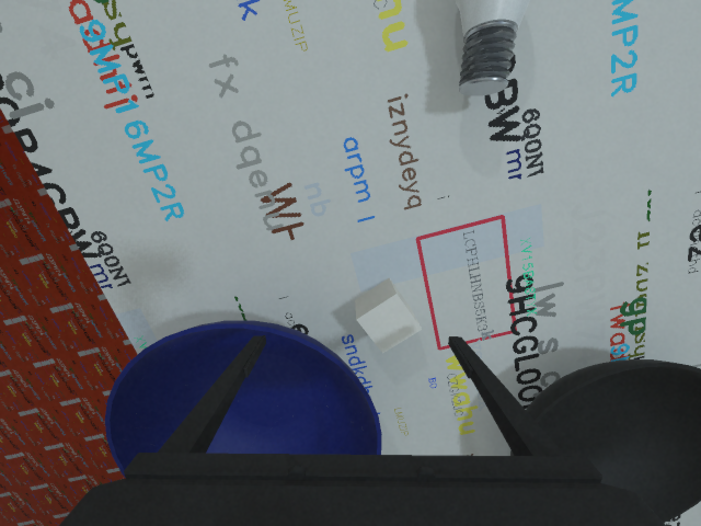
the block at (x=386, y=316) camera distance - 17.7 centimetres
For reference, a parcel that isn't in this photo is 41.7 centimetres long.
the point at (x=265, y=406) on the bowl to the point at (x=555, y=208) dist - 27.4 centimetres
